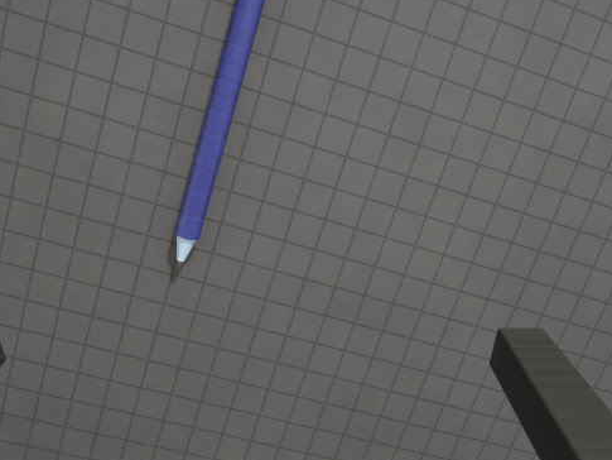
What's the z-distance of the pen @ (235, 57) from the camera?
Approx. 6.3 inches

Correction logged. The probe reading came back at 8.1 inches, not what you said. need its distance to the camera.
8.1 inches

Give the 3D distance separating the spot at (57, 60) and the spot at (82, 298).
Approx. 4.7 inches

